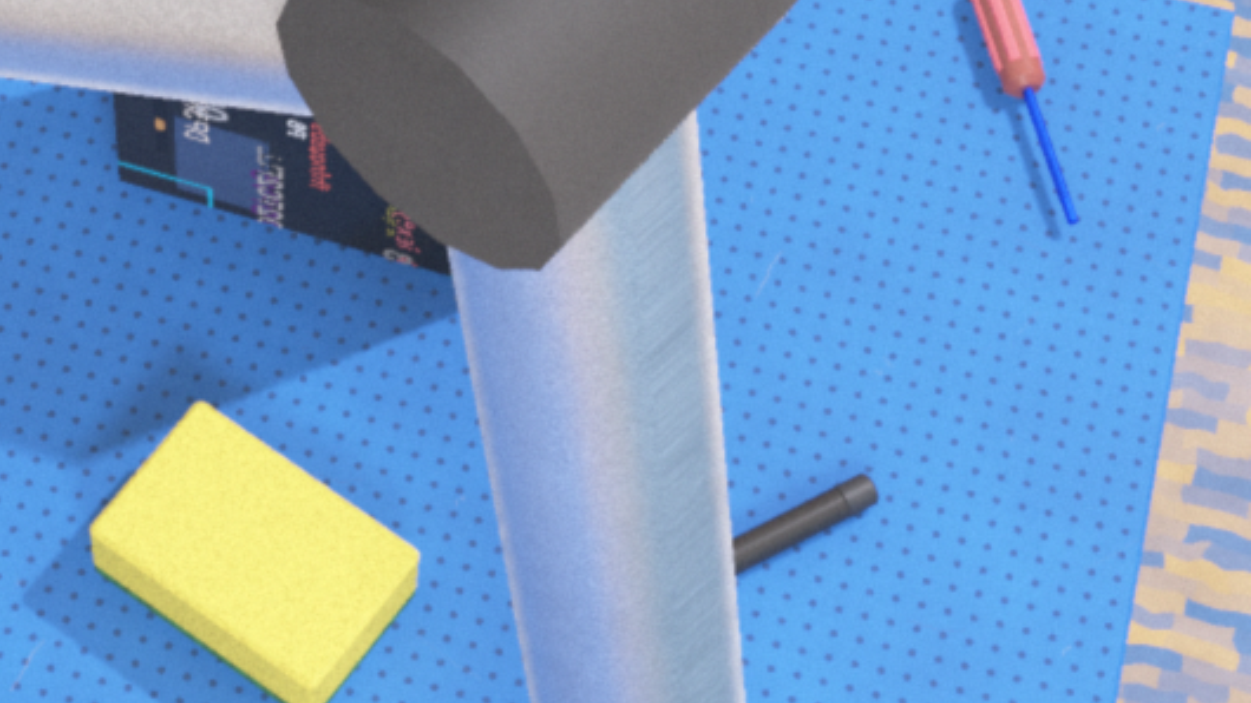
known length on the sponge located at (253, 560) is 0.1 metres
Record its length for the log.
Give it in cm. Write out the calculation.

True size = 10.0 cm (from the question)
Answer: 10.0 cm
